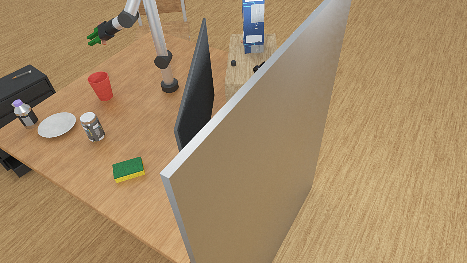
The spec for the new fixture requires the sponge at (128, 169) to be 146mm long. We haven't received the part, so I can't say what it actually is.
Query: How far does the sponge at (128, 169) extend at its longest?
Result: About 103mm
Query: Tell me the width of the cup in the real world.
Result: About 77mm
